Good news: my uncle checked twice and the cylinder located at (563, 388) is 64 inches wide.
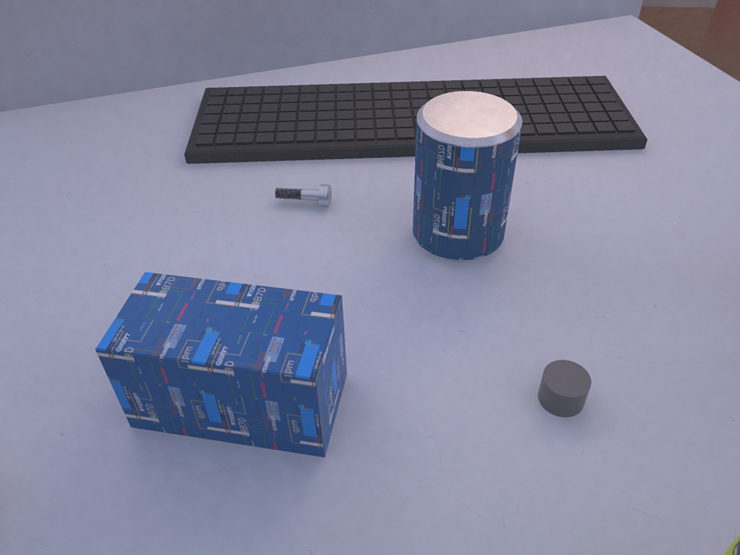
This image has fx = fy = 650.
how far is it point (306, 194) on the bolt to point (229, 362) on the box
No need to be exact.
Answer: roughly 10 inches
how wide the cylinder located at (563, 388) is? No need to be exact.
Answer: 64 inches can't be right. It looks like about 1 inch.
